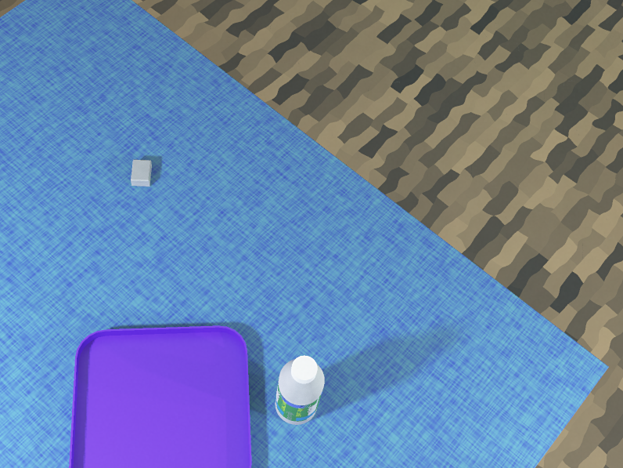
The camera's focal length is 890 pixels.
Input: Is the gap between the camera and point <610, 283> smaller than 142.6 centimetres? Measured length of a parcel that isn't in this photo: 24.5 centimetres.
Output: no
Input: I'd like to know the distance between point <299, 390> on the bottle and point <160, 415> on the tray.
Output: 20.2 centimetres
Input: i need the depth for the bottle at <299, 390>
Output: 104.9 centimetres
